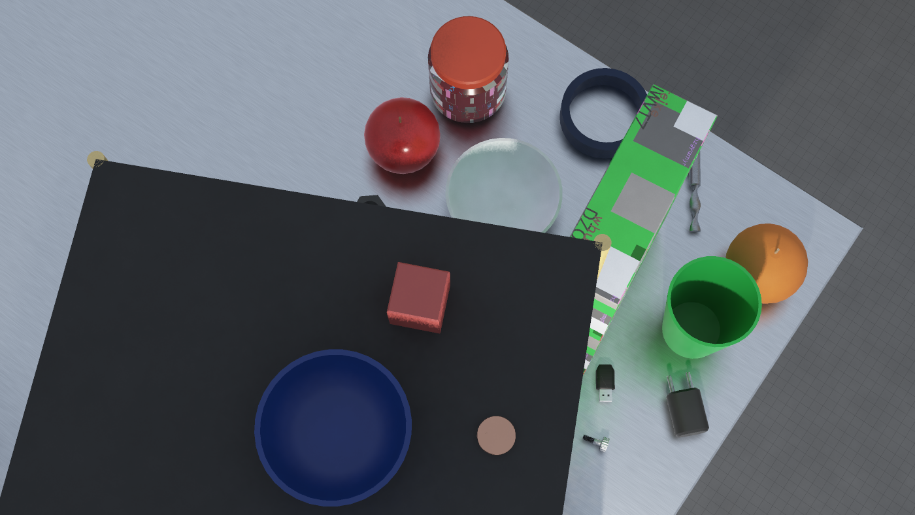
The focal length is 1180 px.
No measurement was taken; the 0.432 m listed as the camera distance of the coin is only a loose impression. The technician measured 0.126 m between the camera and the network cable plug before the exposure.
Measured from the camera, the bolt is 1.143 m away.
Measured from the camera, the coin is 0.642 m away.
